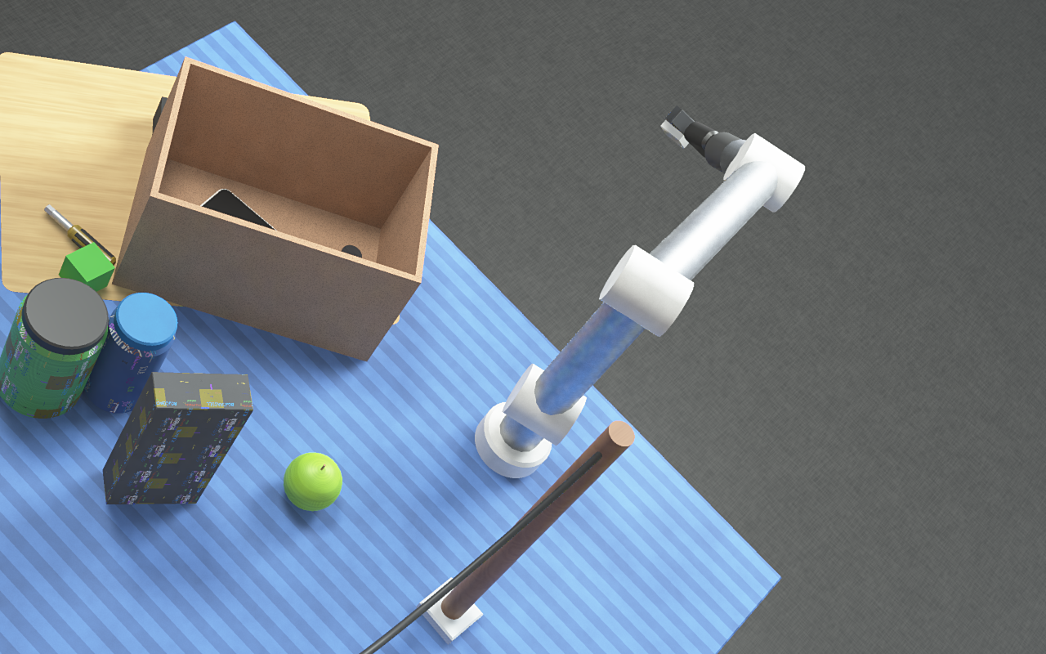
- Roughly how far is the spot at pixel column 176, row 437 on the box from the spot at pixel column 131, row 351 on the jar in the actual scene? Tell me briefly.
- About 0.11 metres, straight-line.
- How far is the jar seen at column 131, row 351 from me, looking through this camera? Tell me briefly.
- About 1.72 metres.
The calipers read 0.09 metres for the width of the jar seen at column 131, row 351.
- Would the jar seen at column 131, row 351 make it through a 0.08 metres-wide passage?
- No
